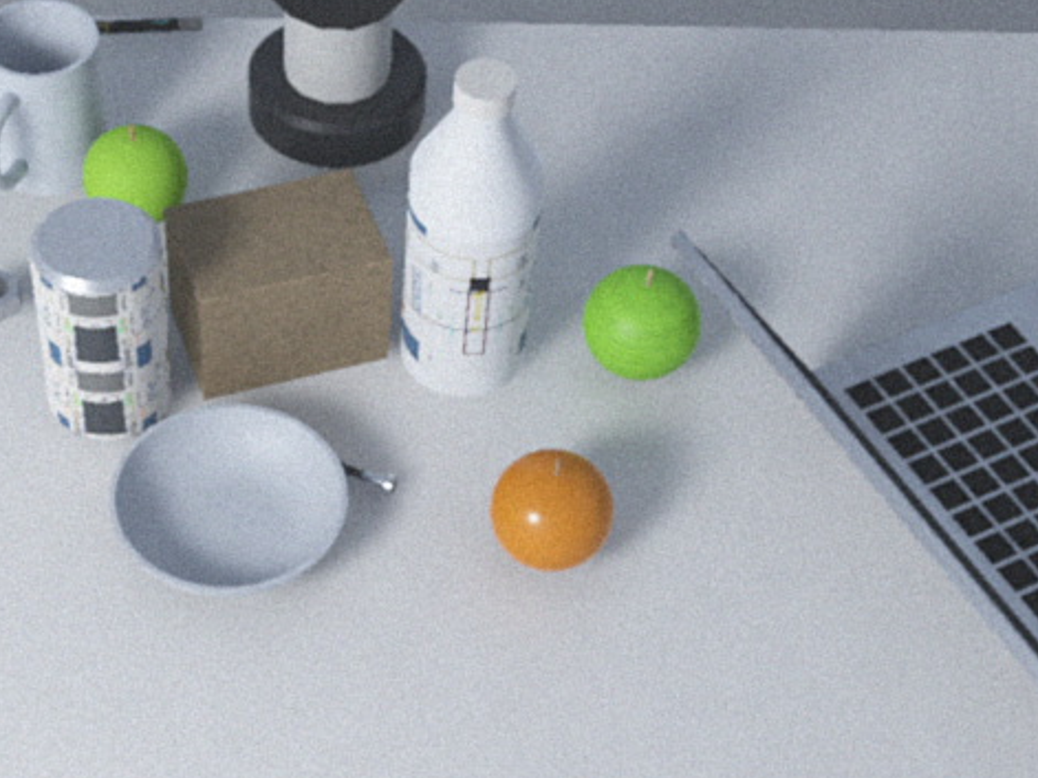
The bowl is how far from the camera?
115 centimeters

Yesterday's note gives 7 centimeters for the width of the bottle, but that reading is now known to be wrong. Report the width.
6 centimeters

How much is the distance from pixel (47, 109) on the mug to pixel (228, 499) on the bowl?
26 centimeters

